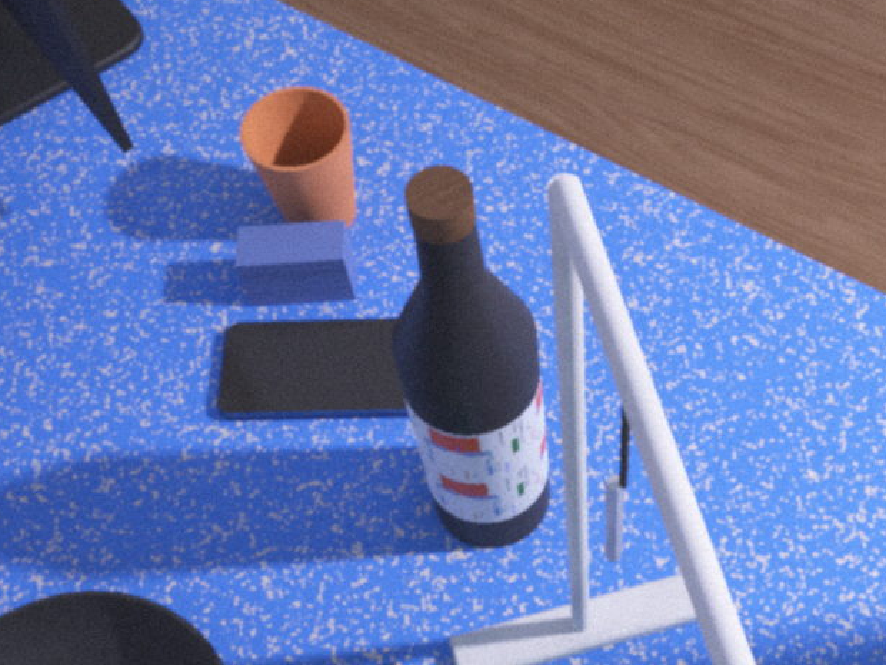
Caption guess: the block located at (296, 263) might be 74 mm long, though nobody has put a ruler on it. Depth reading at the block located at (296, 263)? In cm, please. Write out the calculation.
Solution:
True size ≈ 8.0 cm
Opposite edges: (235, 267), (354, 259)
Size in the image = √((354 - 235)² + (267 - 259)²) = 119 px
Focal length ≈ 1240 px
Depth = focal length · true size / size in the image = 1240 · 8.0 / 119 = 83.4 cm
